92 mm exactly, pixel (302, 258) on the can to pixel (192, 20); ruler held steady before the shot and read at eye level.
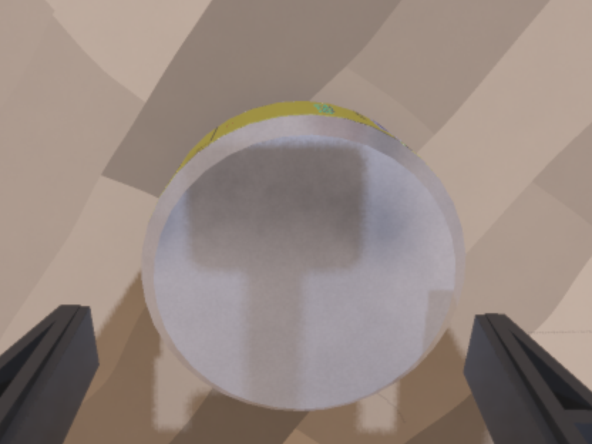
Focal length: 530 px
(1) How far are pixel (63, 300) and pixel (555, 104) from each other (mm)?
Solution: about 209 mm
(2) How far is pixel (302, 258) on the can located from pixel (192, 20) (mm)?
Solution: 92 mm
